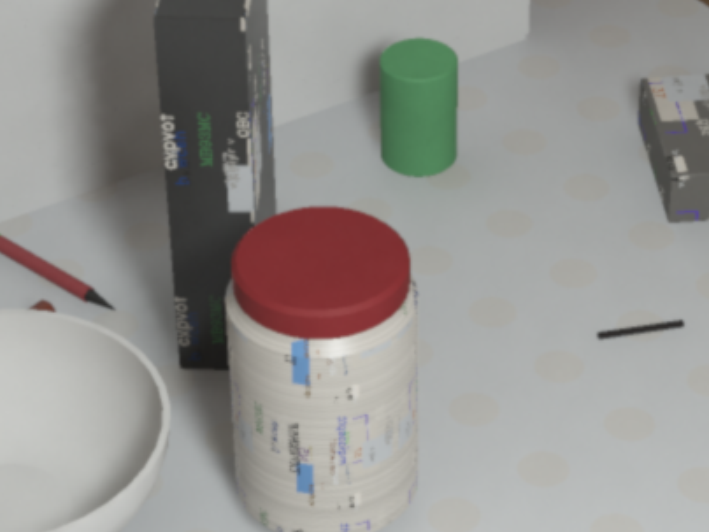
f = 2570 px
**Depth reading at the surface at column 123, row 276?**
Approximately 120.4 cm.

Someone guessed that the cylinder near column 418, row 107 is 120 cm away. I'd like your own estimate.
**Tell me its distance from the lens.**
Approximately 123.5 cm.

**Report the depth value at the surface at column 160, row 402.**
Approximately 105.6 cm.

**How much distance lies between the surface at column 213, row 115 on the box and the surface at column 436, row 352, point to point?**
Approximately 16.8 cm.

